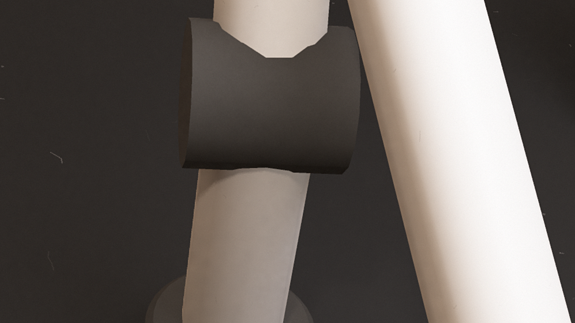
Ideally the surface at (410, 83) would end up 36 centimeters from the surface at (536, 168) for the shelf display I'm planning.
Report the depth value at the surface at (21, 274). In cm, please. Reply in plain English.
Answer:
About 78.7 cm.
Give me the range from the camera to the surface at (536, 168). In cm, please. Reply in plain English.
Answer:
The camera is 93.2 cm from the surface at (536, 168).
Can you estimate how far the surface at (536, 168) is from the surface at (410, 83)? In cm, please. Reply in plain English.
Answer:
Close to 42.1 cm.
